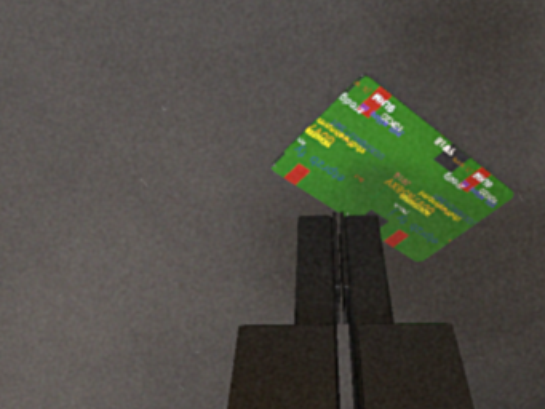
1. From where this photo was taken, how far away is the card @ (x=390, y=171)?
19.5 centimeters from the camera.
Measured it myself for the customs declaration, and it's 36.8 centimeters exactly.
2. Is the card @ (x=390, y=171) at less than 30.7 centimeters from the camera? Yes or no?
no
